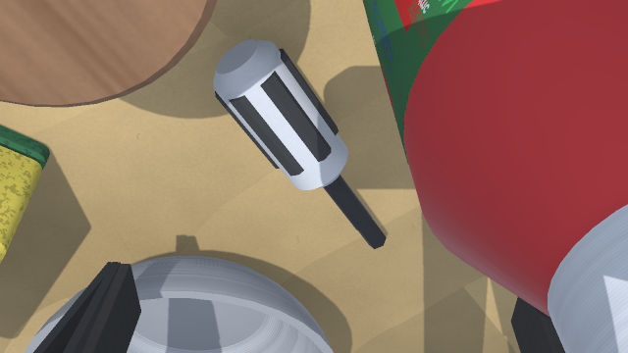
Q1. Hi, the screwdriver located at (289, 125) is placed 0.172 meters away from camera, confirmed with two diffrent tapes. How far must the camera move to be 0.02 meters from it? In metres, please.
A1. 0.152

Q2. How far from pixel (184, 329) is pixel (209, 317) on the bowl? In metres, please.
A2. 0.015

